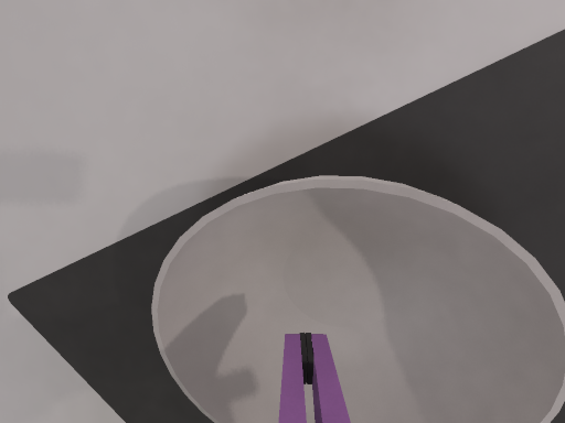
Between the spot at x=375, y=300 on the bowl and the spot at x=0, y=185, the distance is 26.8 cm.
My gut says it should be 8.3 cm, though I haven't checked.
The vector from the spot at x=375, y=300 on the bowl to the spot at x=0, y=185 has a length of 26.8 cm.
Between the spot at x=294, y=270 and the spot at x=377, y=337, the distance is 7 cm.
